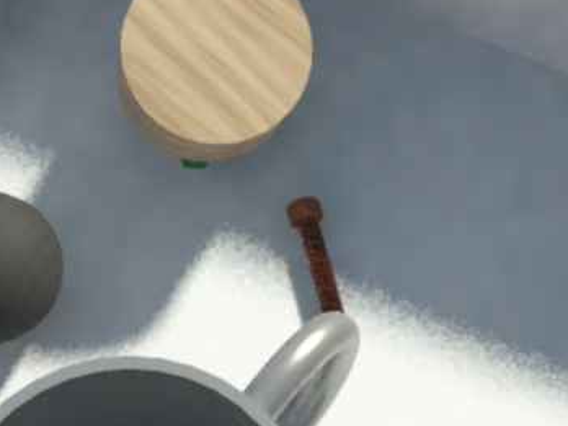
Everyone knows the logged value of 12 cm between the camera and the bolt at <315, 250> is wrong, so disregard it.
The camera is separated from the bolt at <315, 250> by 51 cm.
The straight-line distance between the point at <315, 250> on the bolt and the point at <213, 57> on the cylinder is 6 cm.
